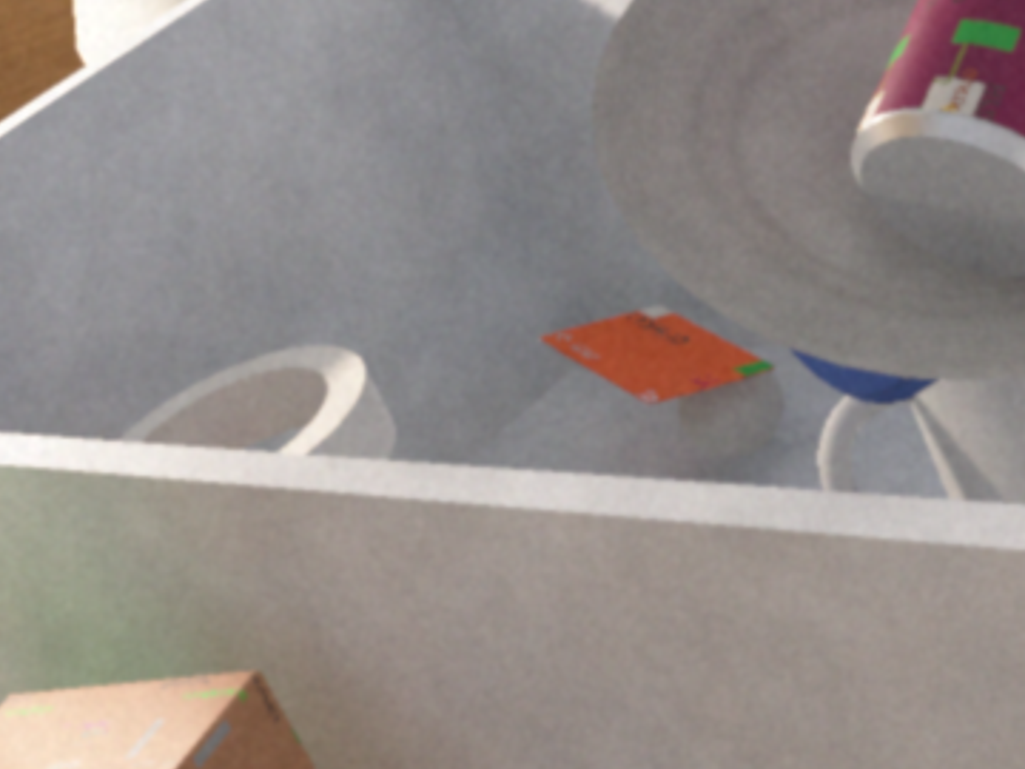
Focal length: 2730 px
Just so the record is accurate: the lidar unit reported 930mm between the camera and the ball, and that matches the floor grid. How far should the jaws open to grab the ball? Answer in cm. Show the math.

Distance from the camera: about 93.0 cm (given)
Edges: (686, 433), (782, 406)
Apparent size = sqrt((782 - 686)^2 + (433 - 406)^2) = 100 px
Actual size = distance from the camera * apparent size / focal length = 93.0 * 100 / 2730 = 3.4 cm
